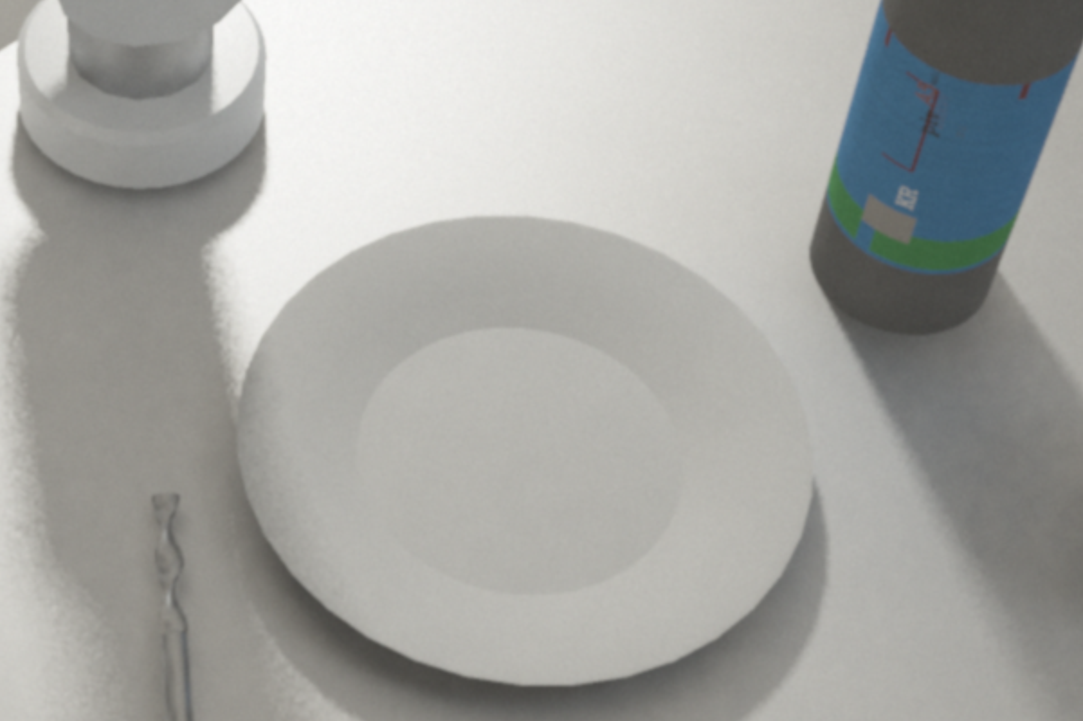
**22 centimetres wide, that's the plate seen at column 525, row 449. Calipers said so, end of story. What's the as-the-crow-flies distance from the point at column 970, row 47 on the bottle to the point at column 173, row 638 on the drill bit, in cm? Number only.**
35.8

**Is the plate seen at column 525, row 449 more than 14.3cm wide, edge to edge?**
Yep.

